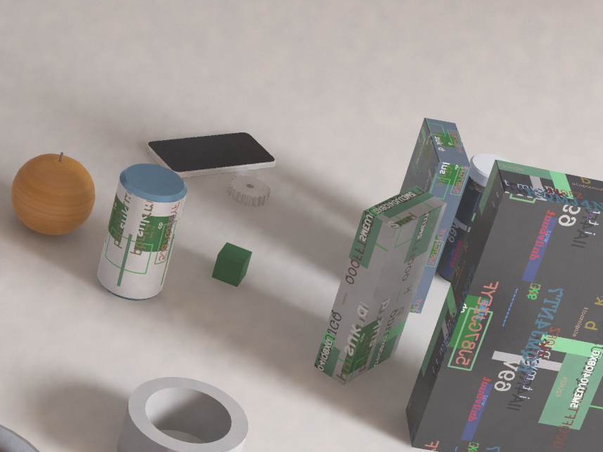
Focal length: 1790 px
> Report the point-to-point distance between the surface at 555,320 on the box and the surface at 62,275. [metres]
0.49 m
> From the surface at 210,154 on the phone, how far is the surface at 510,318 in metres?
0.54 m
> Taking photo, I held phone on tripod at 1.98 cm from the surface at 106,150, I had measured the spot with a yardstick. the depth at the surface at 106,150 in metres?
I think there's been a mix-up: it looks like 1.98 m, not 1.98 cm.
